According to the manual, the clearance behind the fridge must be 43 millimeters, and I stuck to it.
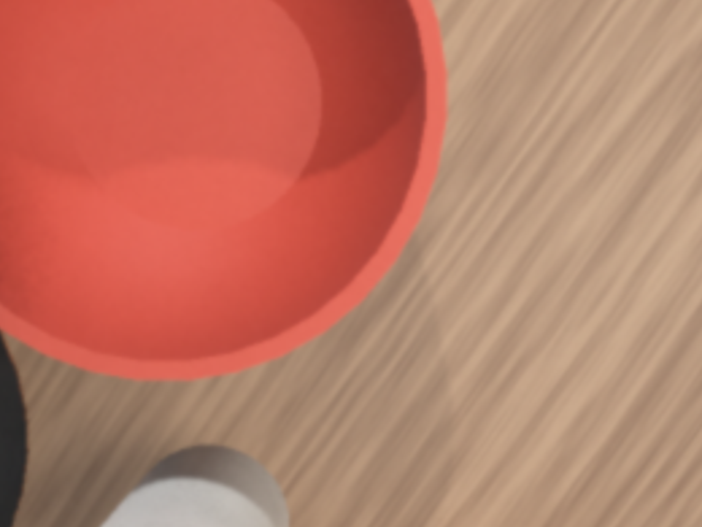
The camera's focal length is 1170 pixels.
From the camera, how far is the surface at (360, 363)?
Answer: Its depth is about 210 millimeters.
